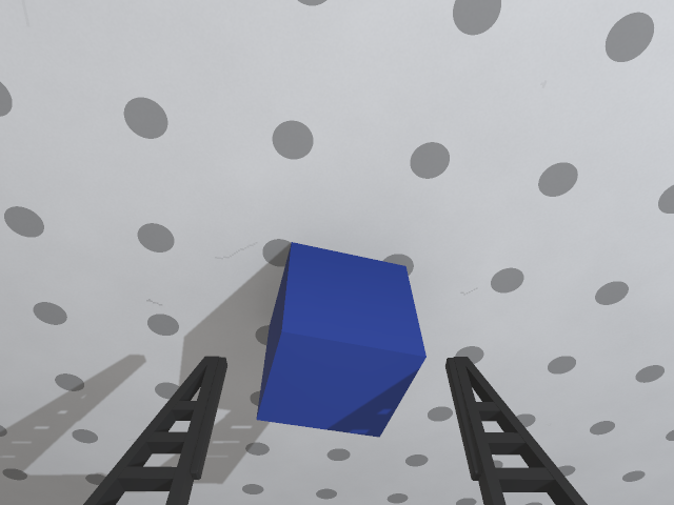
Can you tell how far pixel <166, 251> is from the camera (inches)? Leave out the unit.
6.5
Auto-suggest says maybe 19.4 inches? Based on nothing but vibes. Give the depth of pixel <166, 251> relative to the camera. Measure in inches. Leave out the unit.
6.5
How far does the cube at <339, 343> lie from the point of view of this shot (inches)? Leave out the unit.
5.2
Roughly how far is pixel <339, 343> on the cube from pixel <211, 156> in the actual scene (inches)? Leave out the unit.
2.8
